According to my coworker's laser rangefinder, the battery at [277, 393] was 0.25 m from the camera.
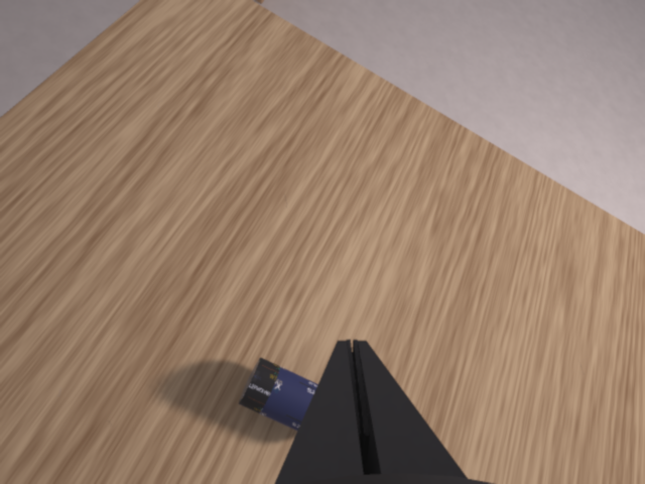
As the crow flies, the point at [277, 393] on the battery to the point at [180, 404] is 0.07 m.
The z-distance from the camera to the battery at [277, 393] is 0.25 m.
